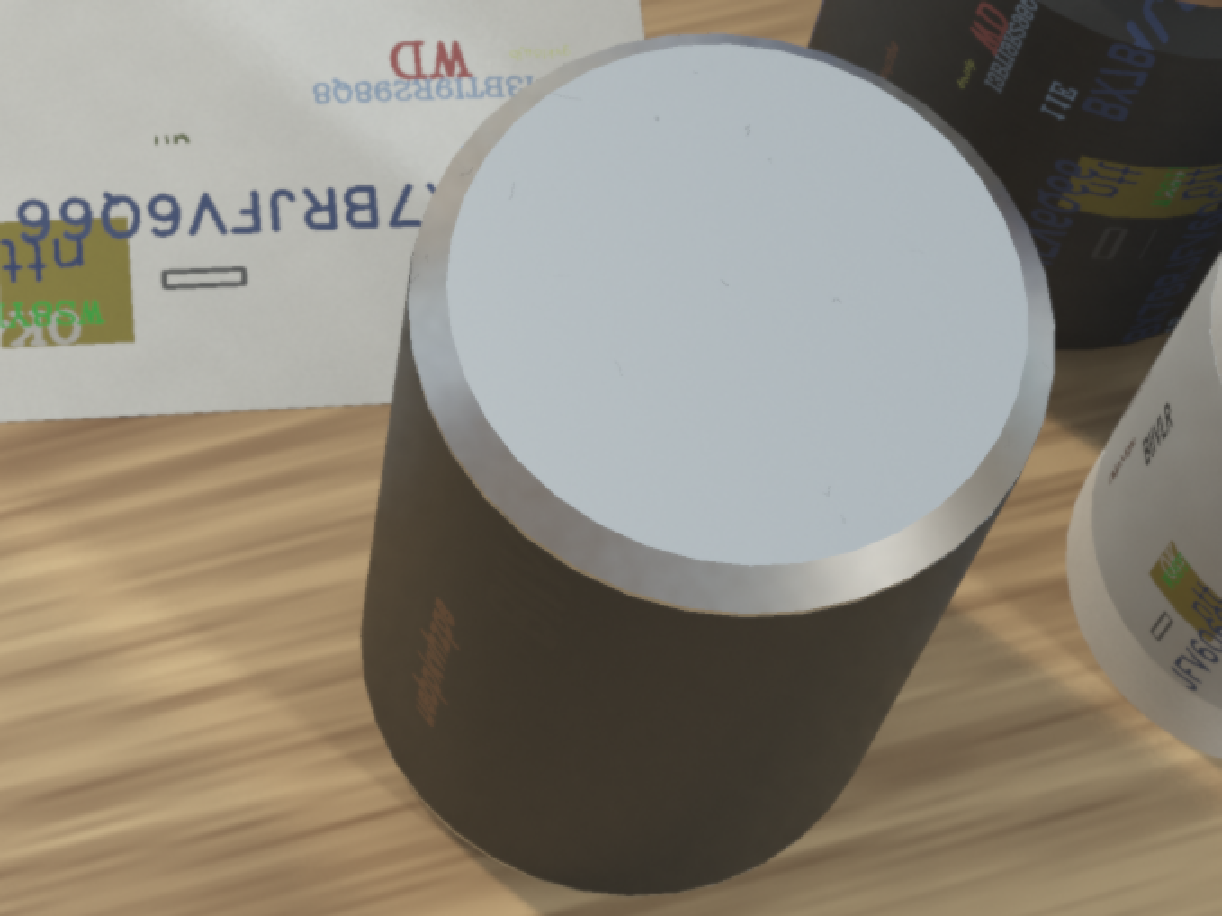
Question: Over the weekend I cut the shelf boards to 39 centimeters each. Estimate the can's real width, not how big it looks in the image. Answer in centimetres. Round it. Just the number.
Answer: 7

